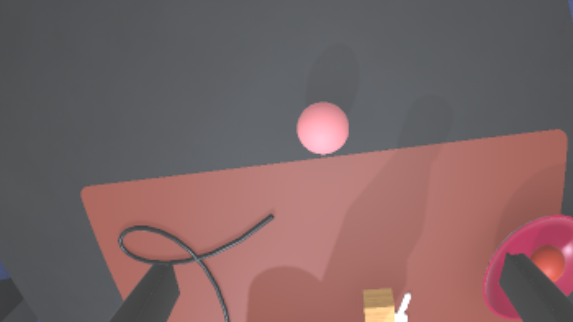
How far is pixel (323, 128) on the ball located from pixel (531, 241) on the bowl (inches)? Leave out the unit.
10.3

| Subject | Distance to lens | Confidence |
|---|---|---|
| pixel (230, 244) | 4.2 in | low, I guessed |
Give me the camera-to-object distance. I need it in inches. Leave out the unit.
14.7

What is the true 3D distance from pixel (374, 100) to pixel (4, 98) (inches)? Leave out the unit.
16.8

